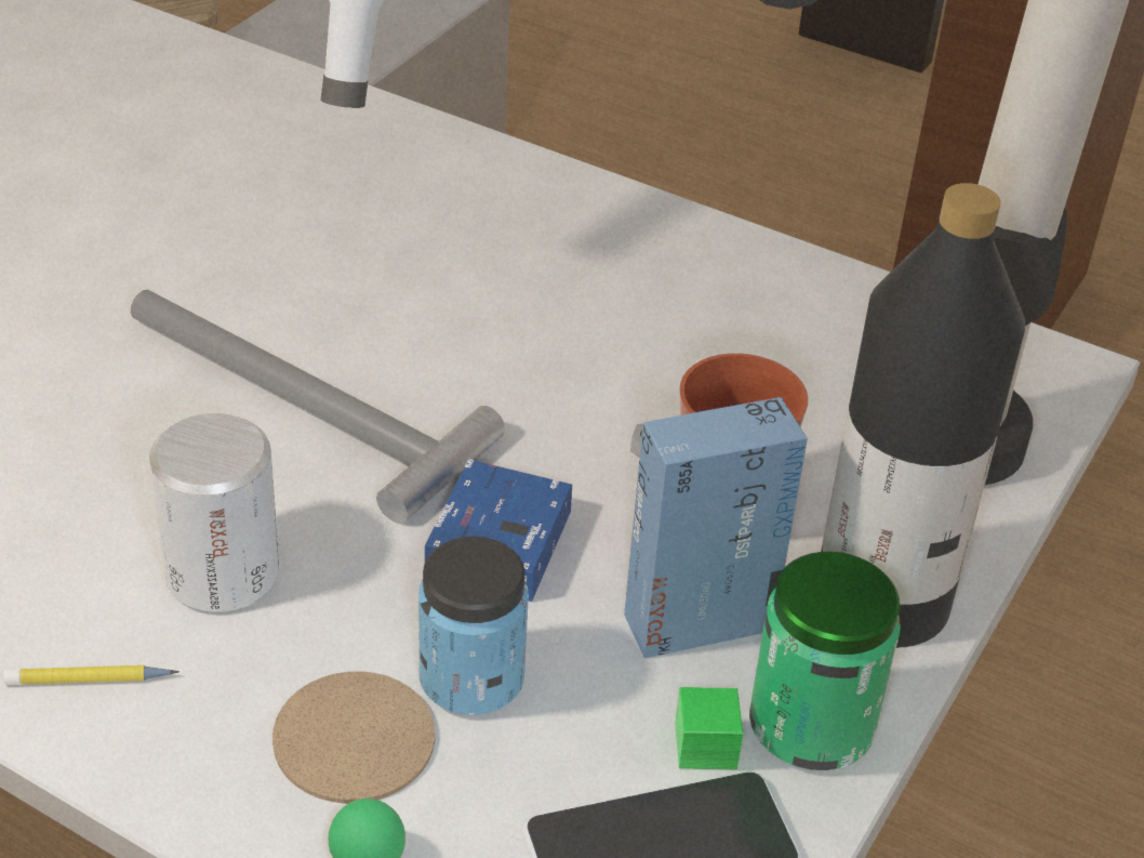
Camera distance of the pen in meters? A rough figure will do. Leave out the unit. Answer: 1.11
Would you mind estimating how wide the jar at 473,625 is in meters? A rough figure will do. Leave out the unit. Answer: 0.06
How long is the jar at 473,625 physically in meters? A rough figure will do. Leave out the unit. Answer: 0.11
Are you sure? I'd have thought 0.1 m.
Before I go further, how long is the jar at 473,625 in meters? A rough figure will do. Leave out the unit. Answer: 0.11
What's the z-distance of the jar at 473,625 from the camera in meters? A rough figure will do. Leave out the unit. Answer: 1.05
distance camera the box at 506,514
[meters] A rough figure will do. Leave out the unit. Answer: 1.2
